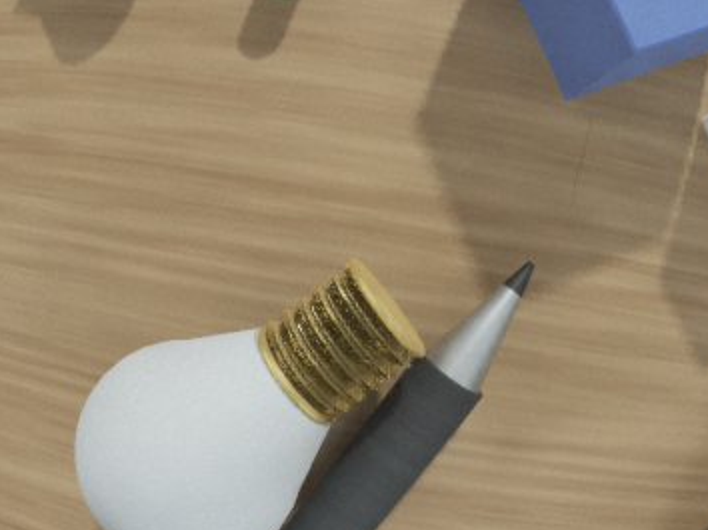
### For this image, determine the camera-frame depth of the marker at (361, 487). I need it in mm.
136mm

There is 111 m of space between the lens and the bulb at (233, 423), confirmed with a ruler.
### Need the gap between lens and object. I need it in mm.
Roughly 111mm. The 111 m figure must have the wrong number or unit.

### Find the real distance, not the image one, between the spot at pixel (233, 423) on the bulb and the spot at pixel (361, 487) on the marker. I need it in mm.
42mm

